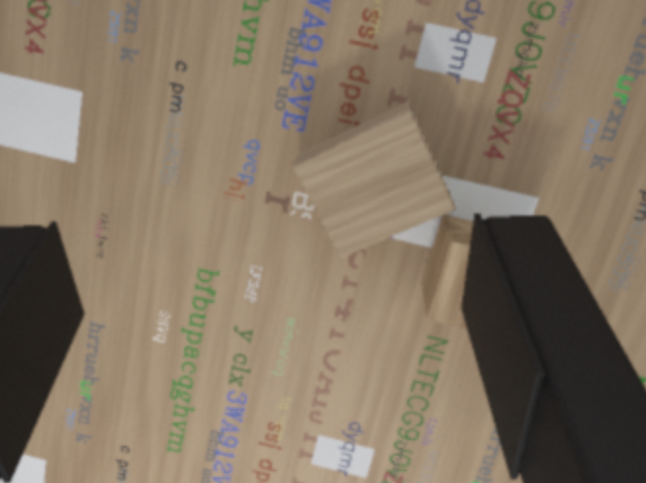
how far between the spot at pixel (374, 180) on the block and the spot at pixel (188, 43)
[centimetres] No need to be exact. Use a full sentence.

Measured point to point, the spot at pixel (374, 180) on the block and the spot at pixel (188, 43) are 13 centimeters apart.

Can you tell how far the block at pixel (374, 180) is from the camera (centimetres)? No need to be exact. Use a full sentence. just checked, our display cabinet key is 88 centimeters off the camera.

The camera sees the block at pixel (374, 180) at a depth of 33 centimeters.

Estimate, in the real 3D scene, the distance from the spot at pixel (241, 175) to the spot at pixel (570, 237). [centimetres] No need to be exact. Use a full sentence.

A string stretched from the spot at pixel (241, 175) to the spot at pixel (570, 237) would measure 20 centimeters.

